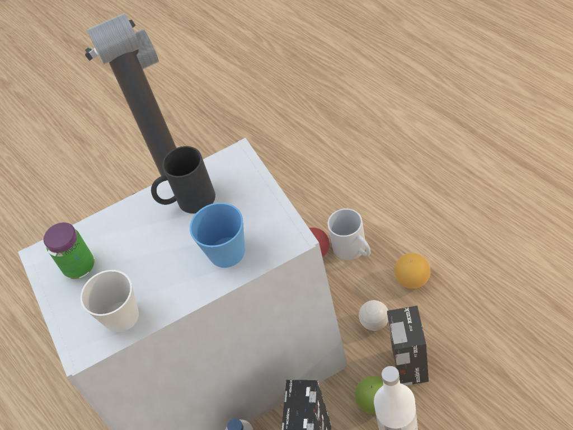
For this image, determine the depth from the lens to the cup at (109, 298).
145cm
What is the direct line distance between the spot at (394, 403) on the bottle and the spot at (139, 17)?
163cm
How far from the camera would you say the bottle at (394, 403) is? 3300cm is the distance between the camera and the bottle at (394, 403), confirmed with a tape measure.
It looks closer to 154cm, so I'd double-check that 3300cm.
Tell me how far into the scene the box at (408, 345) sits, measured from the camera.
166cm
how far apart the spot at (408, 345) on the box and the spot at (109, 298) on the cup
59cm
